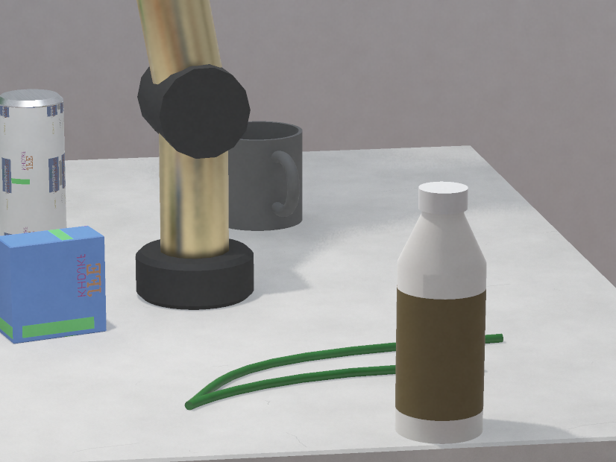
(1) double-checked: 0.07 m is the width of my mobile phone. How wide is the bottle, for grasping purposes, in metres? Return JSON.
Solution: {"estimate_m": 0.05}
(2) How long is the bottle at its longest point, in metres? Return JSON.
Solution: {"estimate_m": 0.16}
